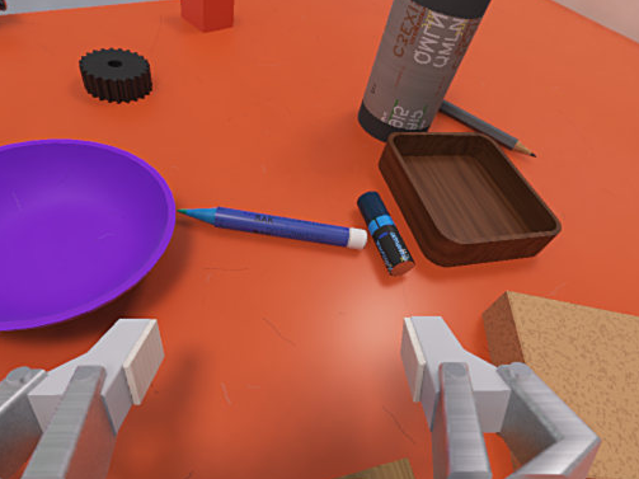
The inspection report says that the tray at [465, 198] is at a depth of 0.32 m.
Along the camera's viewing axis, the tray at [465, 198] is 0.32 m out.
